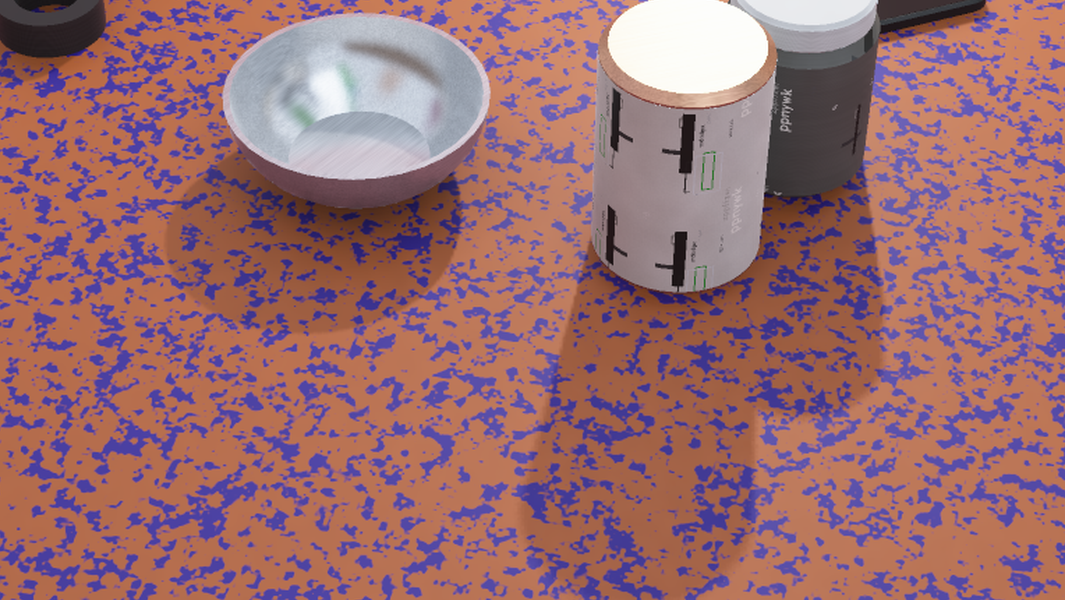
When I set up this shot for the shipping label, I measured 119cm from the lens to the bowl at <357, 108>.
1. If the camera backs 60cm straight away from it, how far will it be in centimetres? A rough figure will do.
179cm.
